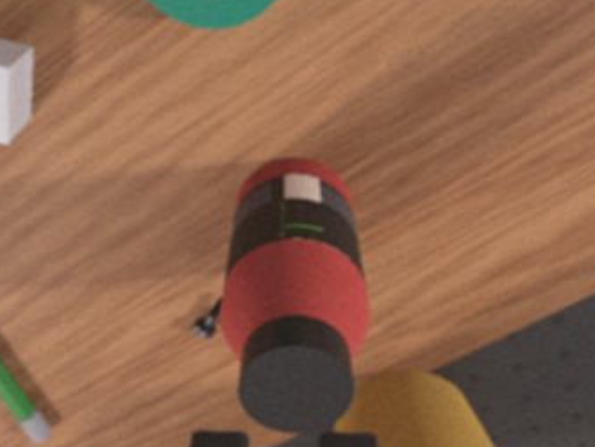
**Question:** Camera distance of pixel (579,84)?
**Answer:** Pixel (579,84) sits about 24.3 cm away.

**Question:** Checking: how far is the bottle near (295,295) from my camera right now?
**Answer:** About 18.5 cm.

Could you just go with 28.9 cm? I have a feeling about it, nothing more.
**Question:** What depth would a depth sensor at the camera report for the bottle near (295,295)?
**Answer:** Maybe 18.5 cm.

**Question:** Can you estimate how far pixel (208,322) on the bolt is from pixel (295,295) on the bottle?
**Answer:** They're about 10.3 cm apart.

